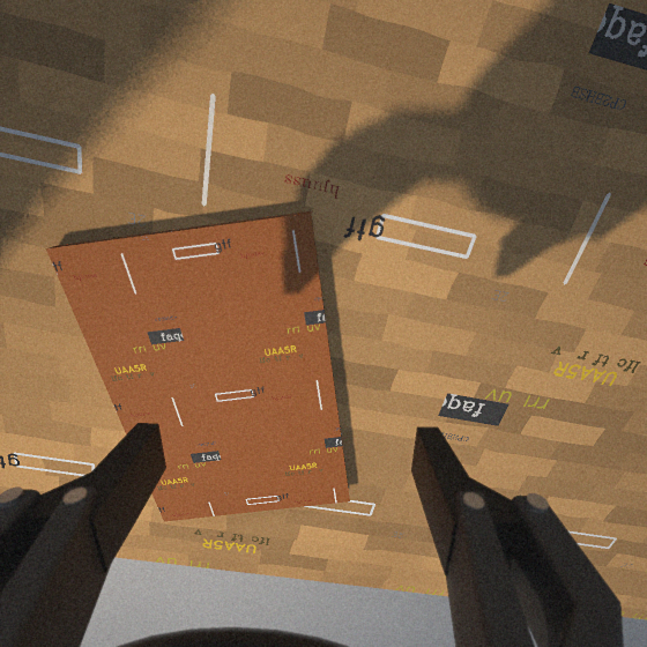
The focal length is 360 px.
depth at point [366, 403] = 20.3cm.
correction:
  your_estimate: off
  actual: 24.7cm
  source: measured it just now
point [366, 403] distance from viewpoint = 24.7cm.
